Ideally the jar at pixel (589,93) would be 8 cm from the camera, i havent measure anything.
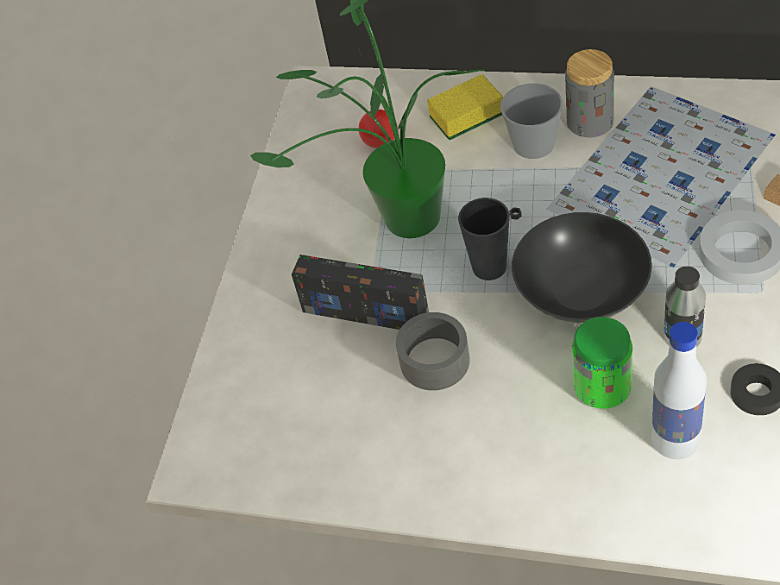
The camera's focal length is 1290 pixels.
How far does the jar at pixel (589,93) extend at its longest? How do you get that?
Distance: about 194.2 cm
Endpoints: (589, 49), (589, 136)
Apparent span = 136 - 49 = 87 px
Physical span = distance * apparent span / focal length = 194.2 * 87 / 1290 = 13.1 cm
